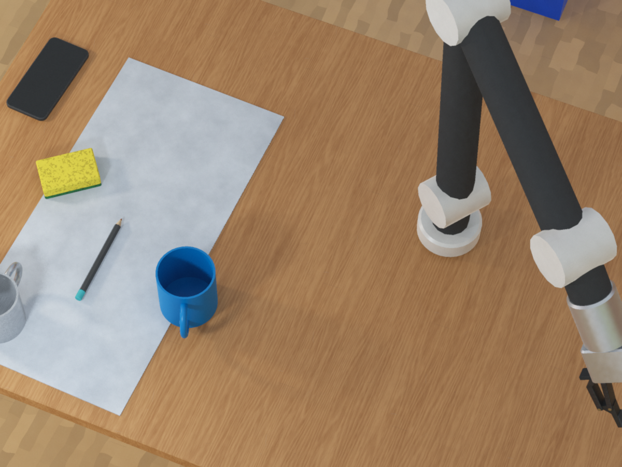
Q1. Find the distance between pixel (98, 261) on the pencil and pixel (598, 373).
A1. 0.77 m.

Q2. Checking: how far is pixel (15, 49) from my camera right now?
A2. 3.69 m.

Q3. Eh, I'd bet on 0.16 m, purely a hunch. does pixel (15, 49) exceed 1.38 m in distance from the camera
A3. Yes.

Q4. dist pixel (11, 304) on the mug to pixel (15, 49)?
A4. 1.39 m.

